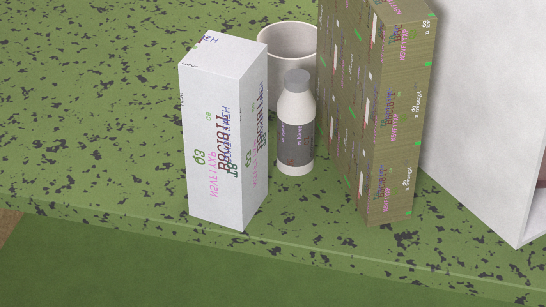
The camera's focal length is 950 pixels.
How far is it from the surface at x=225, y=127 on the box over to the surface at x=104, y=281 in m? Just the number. 1.114
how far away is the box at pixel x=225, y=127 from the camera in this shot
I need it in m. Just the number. 0.991
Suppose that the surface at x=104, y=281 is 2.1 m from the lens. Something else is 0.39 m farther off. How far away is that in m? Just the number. 2.49
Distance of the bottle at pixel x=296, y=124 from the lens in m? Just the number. 1.147
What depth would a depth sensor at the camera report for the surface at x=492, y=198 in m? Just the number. 1.107
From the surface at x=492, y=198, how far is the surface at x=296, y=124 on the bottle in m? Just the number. 0.247
